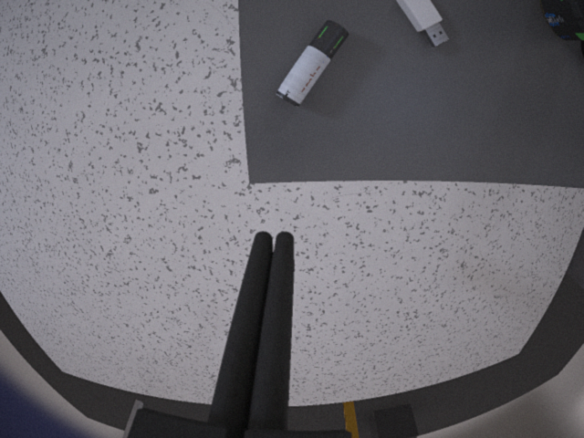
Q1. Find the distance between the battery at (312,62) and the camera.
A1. Approx. 11.8 cm.

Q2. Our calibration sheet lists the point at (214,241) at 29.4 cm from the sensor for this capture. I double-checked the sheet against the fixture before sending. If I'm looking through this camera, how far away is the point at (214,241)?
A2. 29.4 cm.

